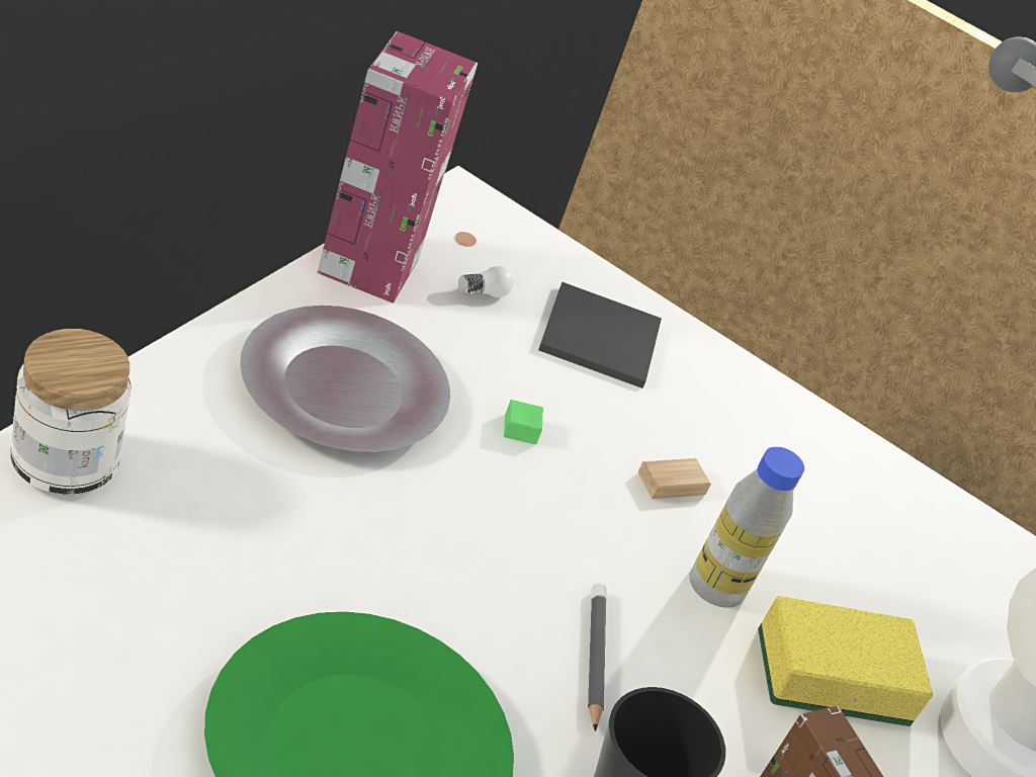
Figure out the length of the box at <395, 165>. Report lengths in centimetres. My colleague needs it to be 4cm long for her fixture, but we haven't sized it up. approx. 21cm
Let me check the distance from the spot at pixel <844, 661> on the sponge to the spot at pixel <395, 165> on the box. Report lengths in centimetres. approx. 50.1cm
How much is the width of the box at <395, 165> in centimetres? approx. 7.9cm
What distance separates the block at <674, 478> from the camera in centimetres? approx. 123.9cm
